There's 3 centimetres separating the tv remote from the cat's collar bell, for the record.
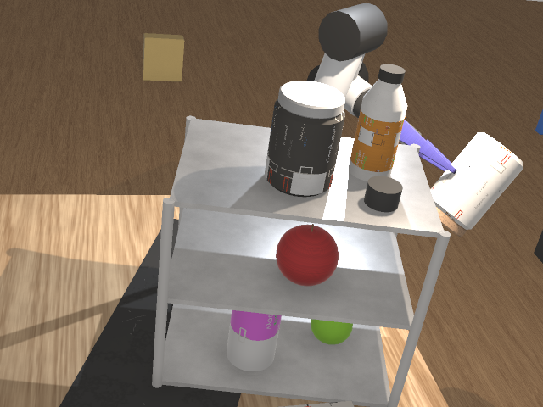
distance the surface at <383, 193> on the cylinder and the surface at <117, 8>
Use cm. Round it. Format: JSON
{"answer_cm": 378}
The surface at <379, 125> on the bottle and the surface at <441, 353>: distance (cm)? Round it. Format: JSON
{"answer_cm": 134}
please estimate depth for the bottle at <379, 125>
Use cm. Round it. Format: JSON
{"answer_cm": 87}
